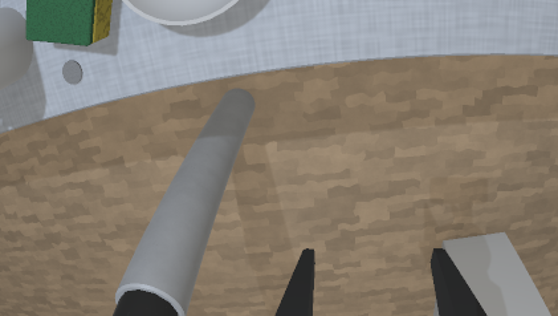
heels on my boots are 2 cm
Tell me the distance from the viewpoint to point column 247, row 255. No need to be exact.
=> About 123 cm from the camera.
